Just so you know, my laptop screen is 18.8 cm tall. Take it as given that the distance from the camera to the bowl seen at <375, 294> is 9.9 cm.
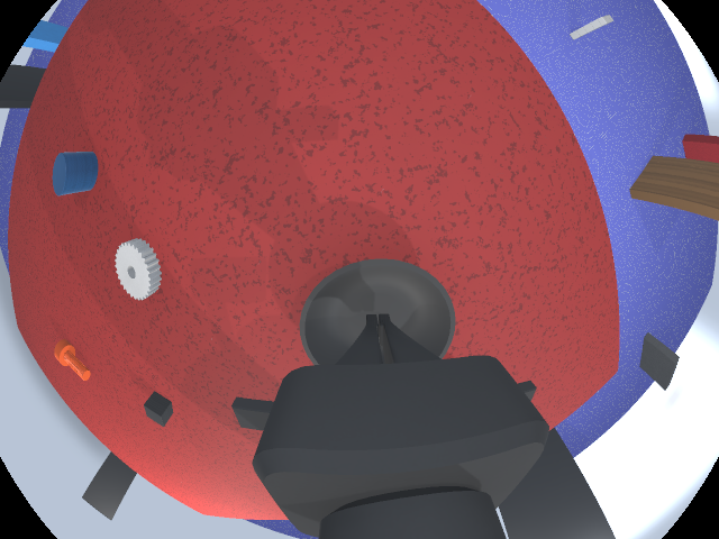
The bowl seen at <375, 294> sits 9.9 cm from the camera.
